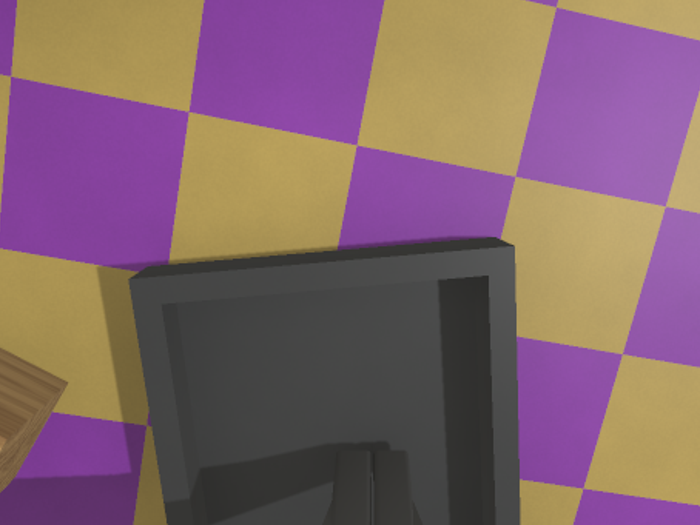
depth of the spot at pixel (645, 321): 0.168 meters
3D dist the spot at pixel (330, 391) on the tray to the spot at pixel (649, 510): 0.11 meters
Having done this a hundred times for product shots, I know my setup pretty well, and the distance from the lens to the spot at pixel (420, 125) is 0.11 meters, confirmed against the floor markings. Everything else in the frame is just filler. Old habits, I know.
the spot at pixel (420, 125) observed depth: 0.11 meters
